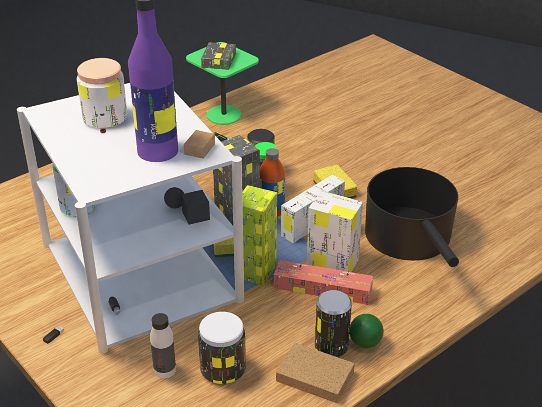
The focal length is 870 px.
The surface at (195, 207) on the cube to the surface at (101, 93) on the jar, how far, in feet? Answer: Approximately 0.9 ft.
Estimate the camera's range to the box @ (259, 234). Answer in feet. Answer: Approximately 5.8 ft.
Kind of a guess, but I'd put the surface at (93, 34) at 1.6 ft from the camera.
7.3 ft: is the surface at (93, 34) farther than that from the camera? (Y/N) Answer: Y.
